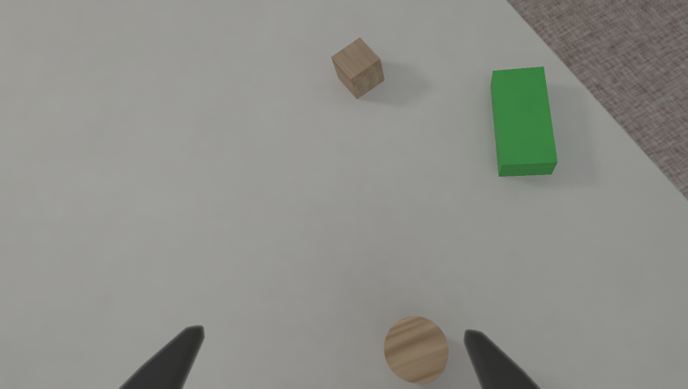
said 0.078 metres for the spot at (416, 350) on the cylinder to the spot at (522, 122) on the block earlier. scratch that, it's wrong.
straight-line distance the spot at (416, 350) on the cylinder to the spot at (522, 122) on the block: 0.17 metres
